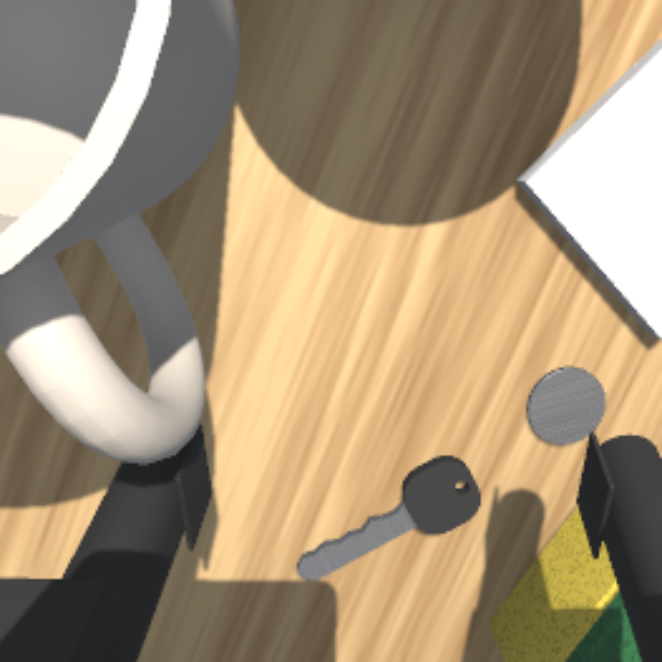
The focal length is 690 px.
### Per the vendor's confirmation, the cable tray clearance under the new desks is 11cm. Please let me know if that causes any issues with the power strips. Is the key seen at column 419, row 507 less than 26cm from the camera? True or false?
True.

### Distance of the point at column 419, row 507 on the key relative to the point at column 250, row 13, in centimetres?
About 13cm.

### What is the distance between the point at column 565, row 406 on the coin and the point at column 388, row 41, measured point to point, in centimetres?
About 10cm.

